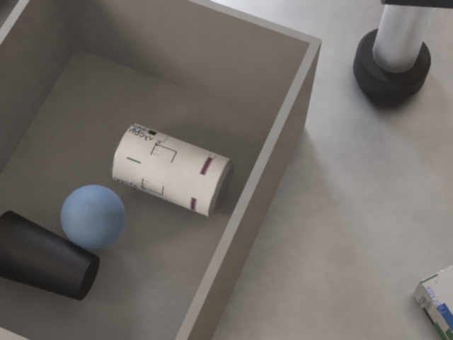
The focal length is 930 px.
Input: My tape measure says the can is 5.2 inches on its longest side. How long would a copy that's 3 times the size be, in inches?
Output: Going by the figure you gave, it's 15.6 inches.
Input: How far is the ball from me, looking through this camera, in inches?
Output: The camera is 37.7 inches from the ball.
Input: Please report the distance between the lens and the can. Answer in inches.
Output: Depth: 39.6 inches.
